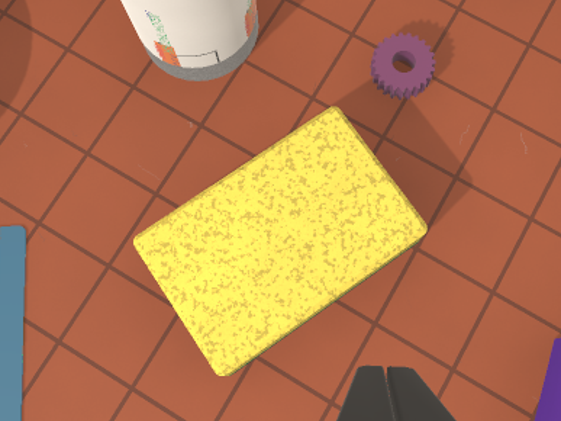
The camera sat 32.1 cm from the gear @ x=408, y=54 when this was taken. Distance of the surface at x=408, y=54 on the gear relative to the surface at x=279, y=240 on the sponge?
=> 10.1 cm
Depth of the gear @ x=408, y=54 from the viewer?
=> 32.1 cm
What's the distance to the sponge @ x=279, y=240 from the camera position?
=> 28.9 cm
